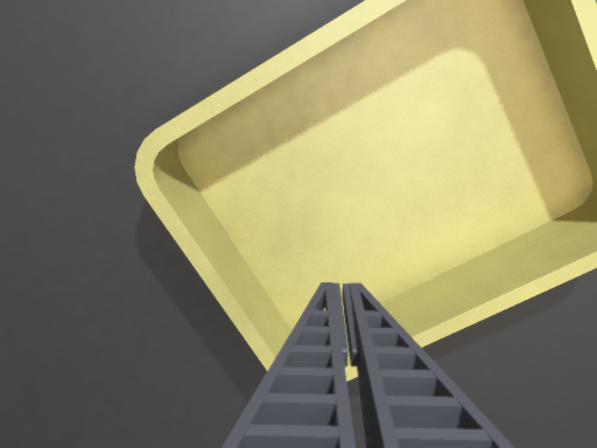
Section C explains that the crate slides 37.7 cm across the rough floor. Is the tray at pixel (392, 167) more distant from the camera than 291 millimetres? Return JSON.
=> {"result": false}
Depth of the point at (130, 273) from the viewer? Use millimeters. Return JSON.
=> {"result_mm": 213}
